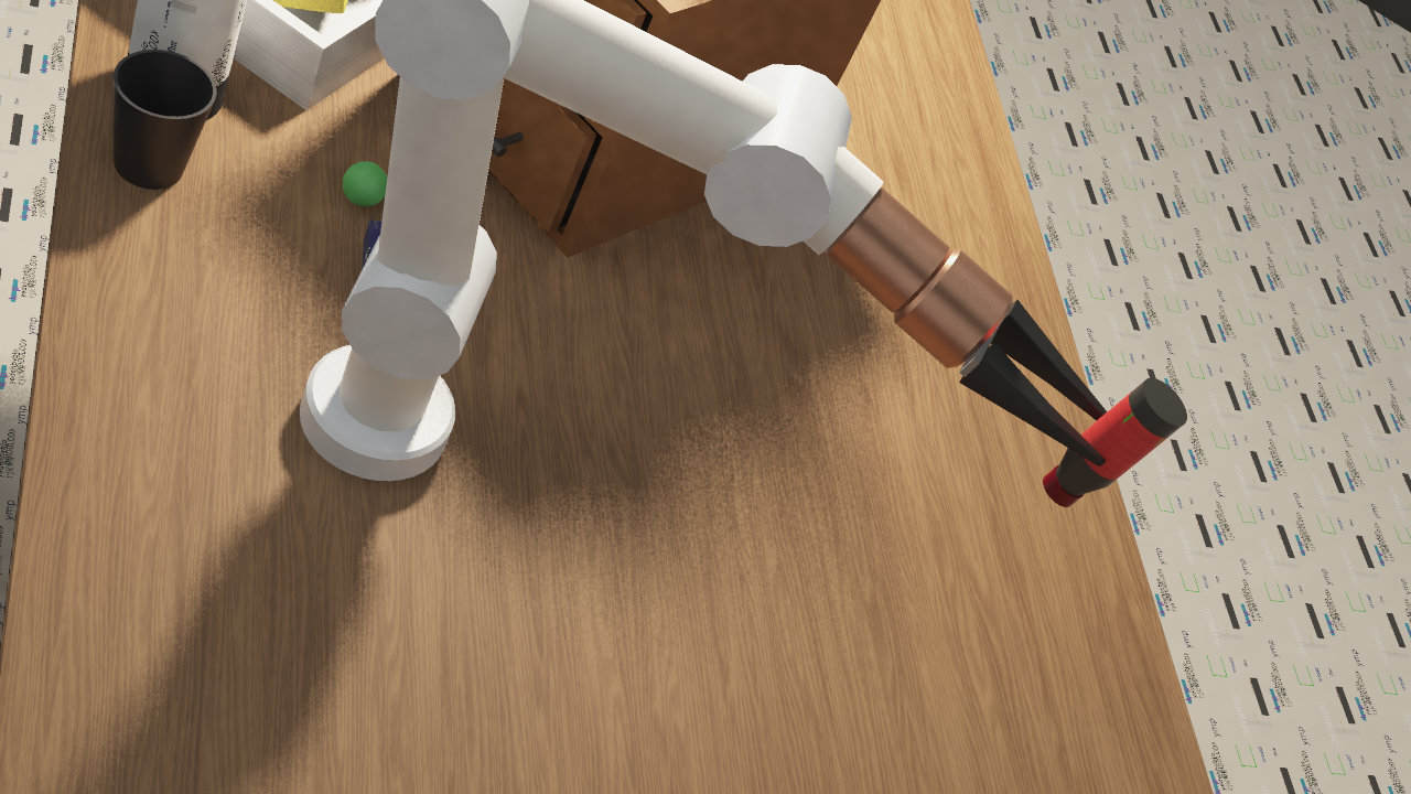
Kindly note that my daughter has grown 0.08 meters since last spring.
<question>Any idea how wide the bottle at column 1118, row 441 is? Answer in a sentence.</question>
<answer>I'd estimate 0.04 meters.</answer>
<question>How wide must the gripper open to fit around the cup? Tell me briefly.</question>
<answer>Around 0.08 meters, I'd say.</answer>
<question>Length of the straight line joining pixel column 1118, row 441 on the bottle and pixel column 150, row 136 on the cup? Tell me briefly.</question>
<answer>Somewhere around 0.82 meters.</answer>
